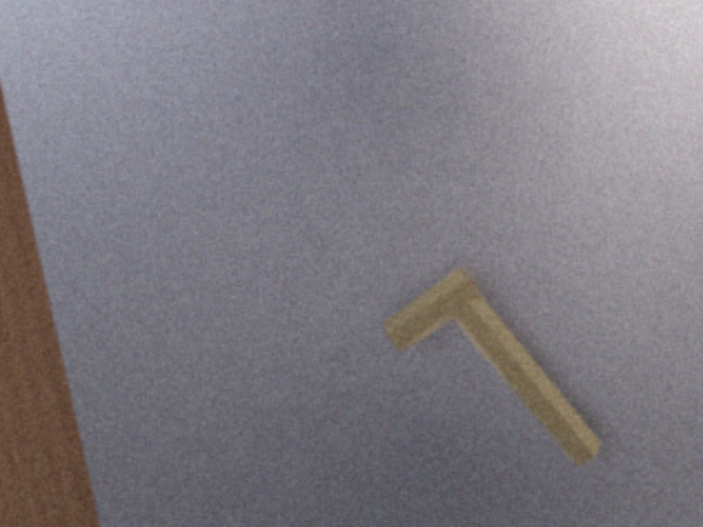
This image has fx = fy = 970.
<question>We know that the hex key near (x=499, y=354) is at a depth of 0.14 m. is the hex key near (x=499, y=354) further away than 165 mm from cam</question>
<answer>no</answer>
